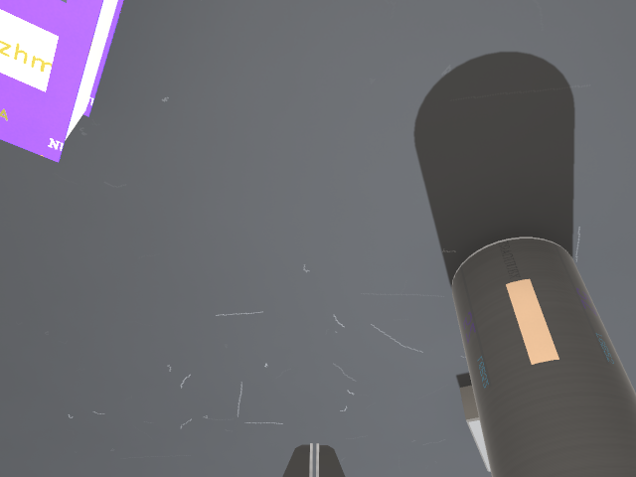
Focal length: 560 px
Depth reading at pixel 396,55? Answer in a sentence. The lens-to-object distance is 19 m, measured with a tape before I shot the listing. It looks closer to 18.7 centimeters, so I'd double-check that 19 m.
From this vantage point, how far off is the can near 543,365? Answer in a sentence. It's roughly 18.6 centimeters from the lens.
